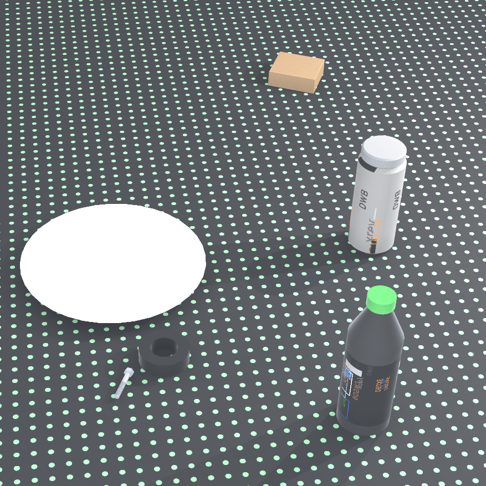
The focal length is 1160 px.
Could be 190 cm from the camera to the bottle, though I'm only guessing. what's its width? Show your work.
Depth ≈ 122.0 cm
Endpoints: (344, 356), (399, 364)
Apparent size = √((399 - 344)² + (364 - 356)²) = 56 px
Actual size = depth · apparent size / focal length = 122.0 · 56 / 1160 = 5.9 cm
